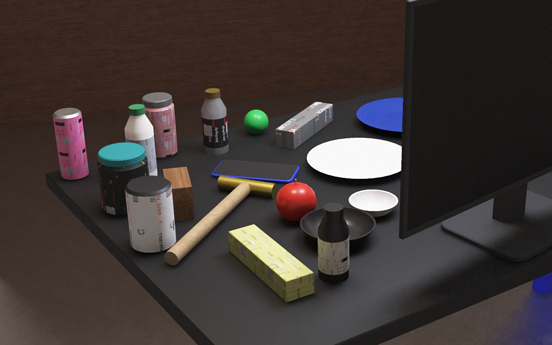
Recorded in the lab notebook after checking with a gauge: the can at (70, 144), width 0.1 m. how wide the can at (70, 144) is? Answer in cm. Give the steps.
Actual span = 10.0 cm (your figure)
Answer: 10.0 cm
